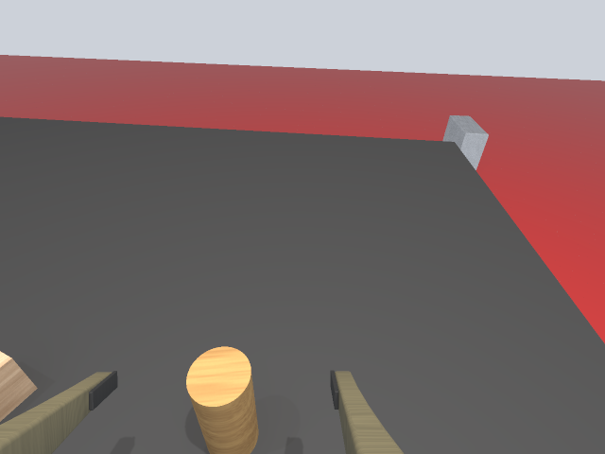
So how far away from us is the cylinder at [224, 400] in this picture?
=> It's 135 mm away.
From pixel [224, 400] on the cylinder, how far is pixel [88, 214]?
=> Approximately 295 mm.
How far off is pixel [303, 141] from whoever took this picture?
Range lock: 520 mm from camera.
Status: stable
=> 520 mm from the camera.
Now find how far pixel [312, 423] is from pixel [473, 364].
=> I get 112 mm.
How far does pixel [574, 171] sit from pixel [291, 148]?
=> It comes to 2153 mm.
